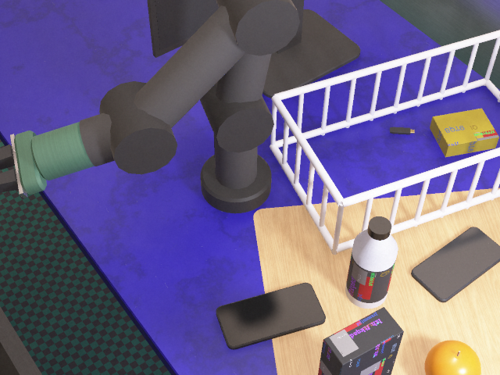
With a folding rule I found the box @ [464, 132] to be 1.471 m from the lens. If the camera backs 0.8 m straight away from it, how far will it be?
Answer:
2.271 m
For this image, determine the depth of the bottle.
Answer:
around 1.175 m
